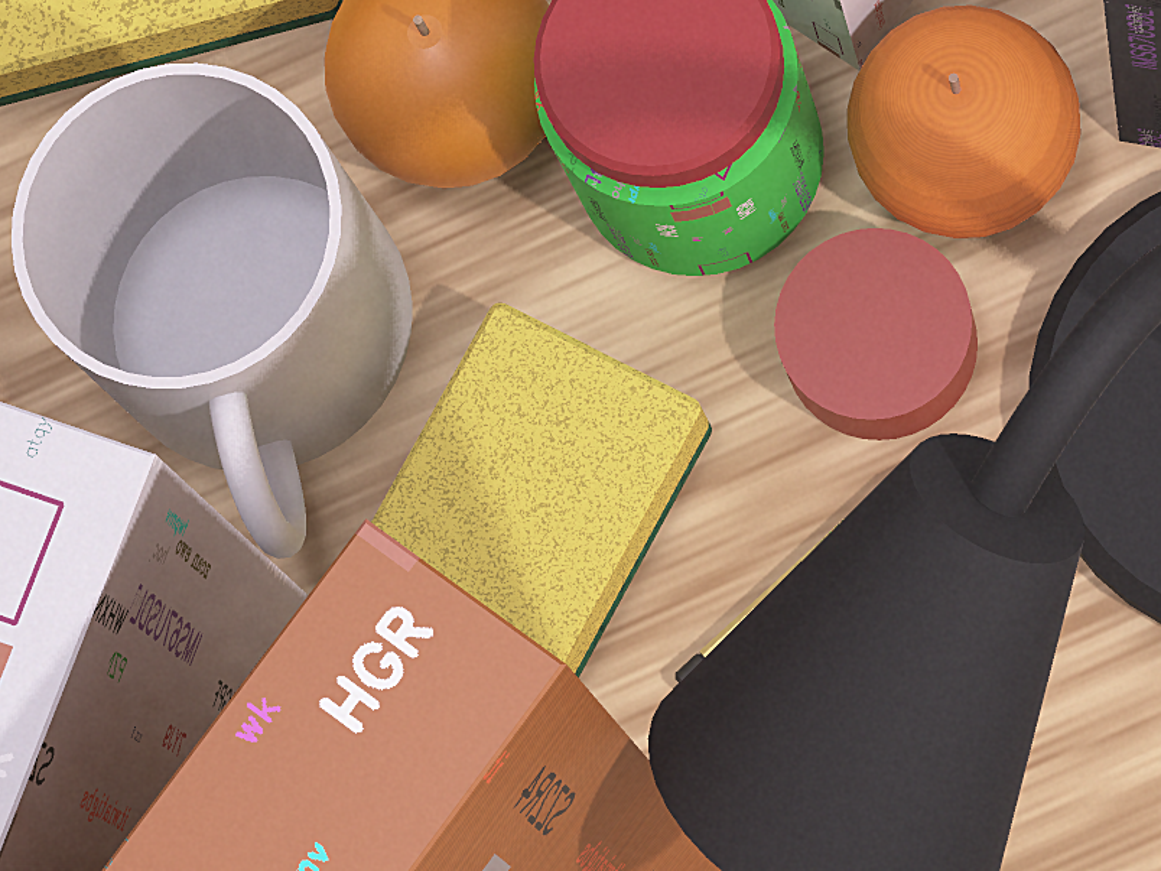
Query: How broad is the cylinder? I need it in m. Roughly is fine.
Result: 0.05 metres, roughly.
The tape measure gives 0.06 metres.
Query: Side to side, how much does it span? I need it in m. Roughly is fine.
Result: No need to estimate: it's 0.06 metres.
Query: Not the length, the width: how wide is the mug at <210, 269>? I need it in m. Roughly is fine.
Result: 0.1 metres
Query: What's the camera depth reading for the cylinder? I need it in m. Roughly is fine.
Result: The depth is 1.35 metres.
